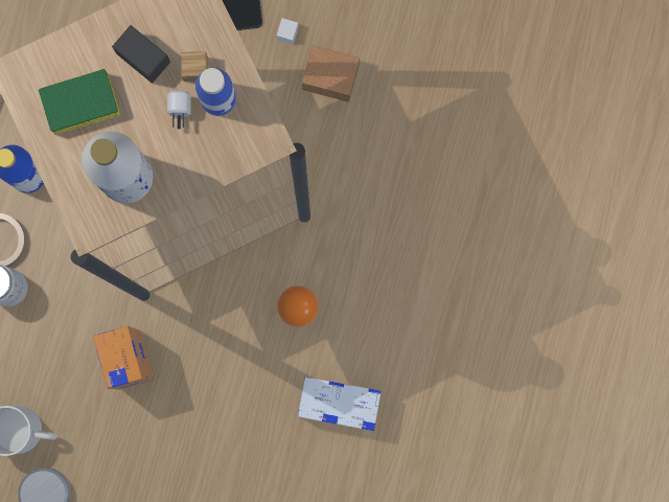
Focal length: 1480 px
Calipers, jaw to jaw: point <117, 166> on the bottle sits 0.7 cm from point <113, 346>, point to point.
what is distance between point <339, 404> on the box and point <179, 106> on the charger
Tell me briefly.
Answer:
Straight line: 0.8 m.
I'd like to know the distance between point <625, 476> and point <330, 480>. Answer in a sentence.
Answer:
The distance is about 0.5 m.
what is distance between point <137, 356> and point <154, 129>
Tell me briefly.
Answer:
Straight line: 0.6 m.
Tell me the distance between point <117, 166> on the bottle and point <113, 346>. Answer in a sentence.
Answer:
Roughly 0.7 m. The 0.7 cm figure must have the wrong number or unit.
